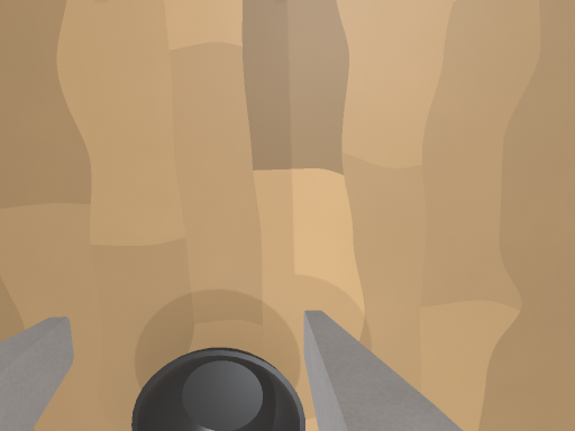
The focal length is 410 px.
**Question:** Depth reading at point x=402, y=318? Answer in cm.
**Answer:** 25.3 cm

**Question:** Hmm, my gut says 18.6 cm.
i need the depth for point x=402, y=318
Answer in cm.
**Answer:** 25.3 cm

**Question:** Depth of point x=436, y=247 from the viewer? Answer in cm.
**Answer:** 24.4 cm

